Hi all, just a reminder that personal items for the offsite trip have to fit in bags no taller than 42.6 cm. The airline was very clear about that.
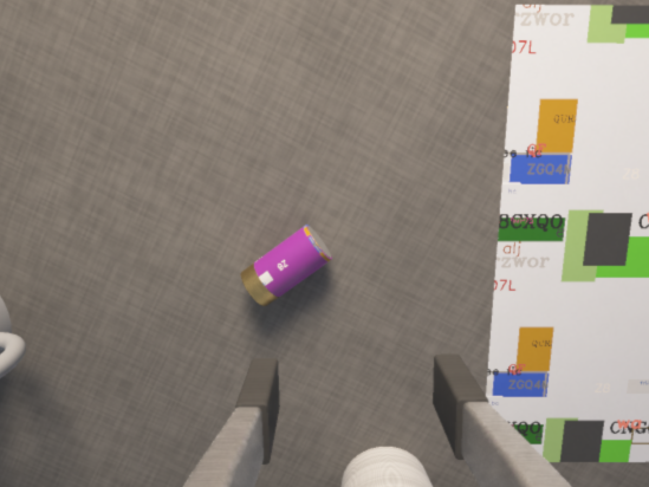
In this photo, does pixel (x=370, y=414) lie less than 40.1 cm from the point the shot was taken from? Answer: yep
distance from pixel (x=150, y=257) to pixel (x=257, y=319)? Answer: approx. 7.8 cm
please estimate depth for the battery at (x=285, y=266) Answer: approx. 26.6 cm
